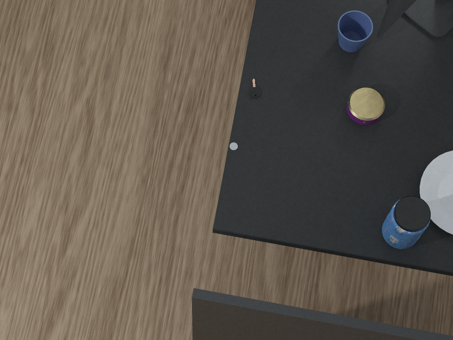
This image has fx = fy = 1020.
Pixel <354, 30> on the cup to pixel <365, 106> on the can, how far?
Roughly 0.21 meters in a straight line.

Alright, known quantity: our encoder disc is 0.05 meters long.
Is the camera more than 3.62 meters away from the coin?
no

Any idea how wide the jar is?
Around 0.08 meters, I'd say.

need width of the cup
0.08 meters or so.

